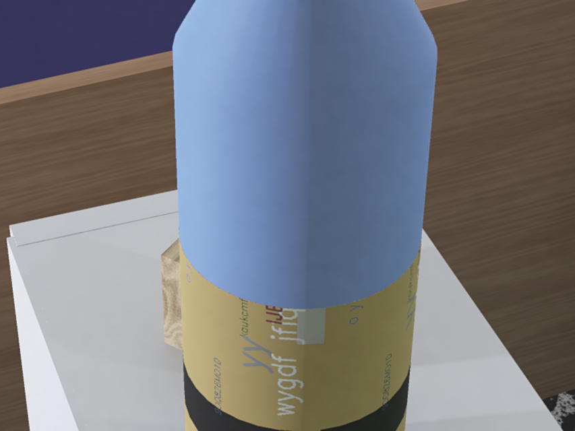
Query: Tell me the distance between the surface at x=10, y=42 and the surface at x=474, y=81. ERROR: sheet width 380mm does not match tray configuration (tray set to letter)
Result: 1690mm
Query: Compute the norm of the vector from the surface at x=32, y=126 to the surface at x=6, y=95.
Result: 32mm
